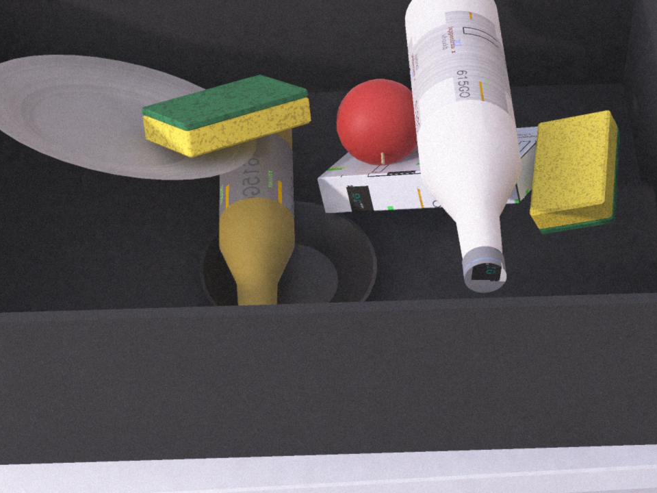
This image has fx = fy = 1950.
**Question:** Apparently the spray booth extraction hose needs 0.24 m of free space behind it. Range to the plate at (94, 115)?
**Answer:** ~1.57 m

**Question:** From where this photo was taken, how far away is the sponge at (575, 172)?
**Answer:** ~1.5 m

